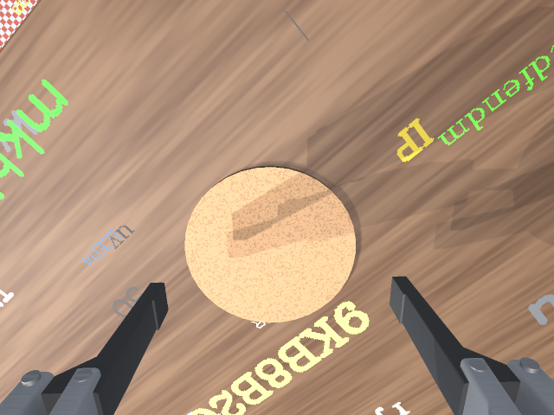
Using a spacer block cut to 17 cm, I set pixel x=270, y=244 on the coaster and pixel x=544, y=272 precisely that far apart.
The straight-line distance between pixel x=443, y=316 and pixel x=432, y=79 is 14.5 cm.
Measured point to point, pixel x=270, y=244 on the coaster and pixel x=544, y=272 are 17 cm apart.
